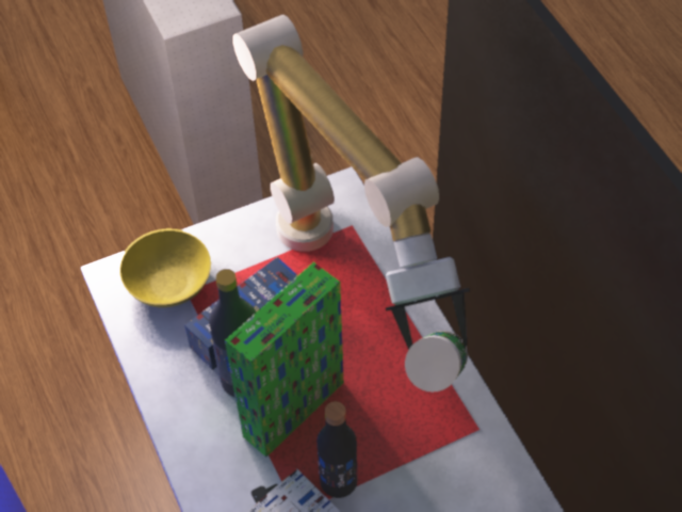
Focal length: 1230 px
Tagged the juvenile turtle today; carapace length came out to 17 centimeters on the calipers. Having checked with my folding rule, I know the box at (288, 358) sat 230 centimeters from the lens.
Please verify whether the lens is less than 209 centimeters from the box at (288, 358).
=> no
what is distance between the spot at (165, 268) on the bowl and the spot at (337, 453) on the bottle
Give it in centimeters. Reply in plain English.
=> I get 70 centimeters.
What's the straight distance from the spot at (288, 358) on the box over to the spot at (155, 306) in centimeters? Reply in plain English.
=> 48 centimeters
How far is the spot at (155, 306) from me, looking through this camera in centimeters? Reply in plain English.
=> It's 266 centimeters away.
